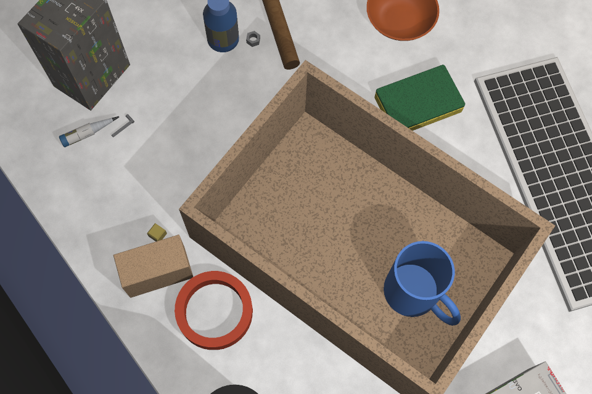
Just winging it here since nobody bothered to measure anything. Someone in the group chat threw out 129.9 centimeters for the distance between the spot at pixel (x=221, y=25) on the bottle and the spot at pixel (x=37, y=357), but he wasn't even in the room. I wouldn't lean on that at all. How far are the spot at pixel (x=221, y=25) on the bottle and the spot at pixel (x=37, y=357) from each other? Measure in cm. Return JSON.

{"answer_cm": 104.1}

